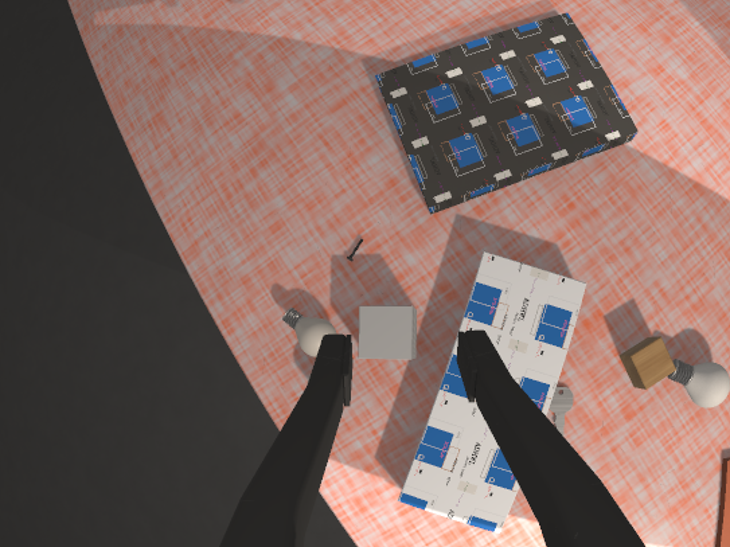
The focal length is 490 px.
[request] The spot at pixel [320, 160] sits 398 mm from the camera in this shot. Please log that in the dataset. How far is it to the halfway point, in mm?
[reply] 199 mm.
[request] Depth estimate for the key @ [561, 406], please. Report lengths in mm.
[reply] 329 mm.
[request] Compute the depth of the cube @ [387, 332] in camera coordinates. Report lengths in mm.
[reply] 329 mm.
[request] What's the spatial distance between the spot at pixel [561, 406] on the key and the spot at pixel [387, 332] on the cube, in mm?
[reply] 140 mm.
